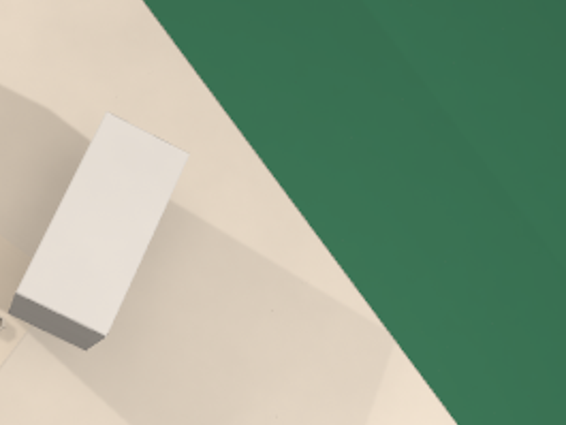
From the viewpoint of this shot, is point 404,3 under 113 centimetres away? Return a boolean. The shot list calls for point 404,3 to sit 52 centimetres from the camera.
False
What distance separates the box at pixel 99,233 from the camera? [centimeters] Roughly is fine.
43 centimetres
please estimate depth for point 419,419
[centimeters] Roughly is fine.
56 centimetres
